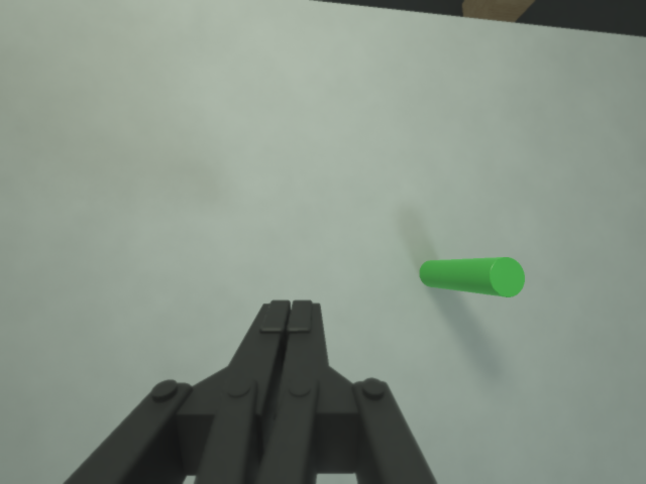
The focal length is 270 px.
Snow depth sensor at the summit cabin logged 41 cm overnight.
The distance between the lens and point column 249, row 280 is 23 cm.
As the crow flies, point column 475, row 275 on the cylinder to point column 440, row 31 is 27.1 cm.
